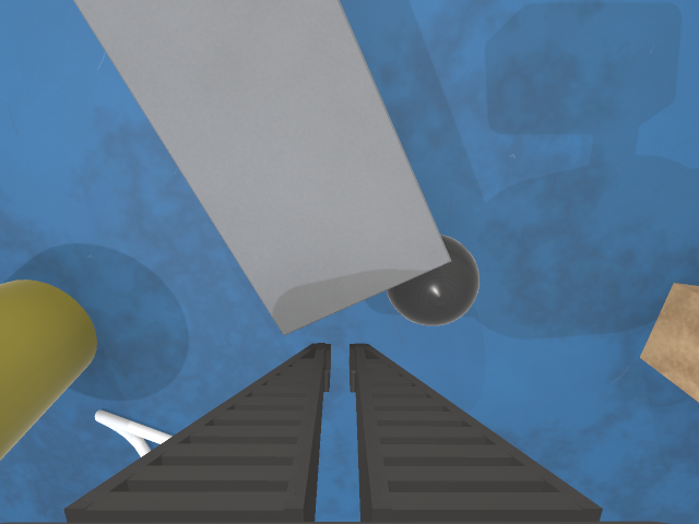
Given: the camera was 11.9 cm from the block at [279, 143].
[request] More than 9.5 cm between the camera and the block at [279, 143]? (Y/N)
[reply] Y
